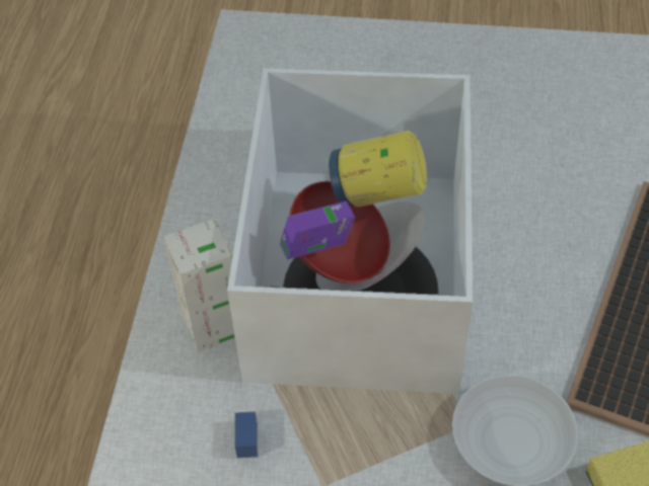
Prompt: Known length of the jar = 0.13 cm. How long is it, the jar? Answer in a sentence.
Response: I think there's been a mix-up: it looks like 0.13 m, not 0.13 cm.

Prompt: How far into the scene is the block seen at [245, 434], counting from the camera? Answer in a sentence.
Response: I'd say 1.39 m.

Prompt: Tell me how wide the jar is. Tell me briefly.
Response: Around 0.09 m across.

